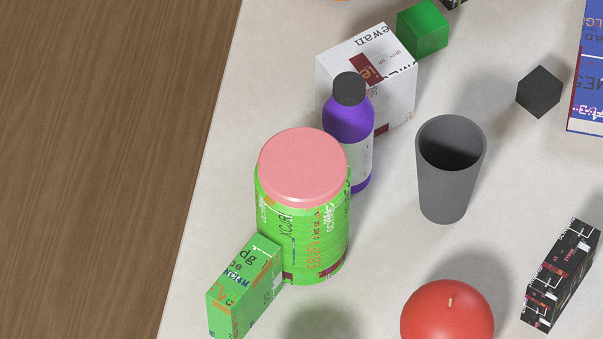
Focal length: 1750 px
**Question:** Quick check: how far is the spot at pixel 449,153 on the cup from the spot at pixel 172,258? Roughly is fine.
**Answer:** My estimate is 3 ft.

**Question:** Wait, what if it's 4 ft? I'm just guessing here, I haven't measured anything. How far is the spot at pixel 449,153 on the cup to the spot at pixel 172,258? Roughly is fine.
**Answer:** About 3 ft apart.

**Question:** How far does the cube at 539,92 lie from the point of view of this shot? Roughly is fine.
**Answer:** 6 ft.

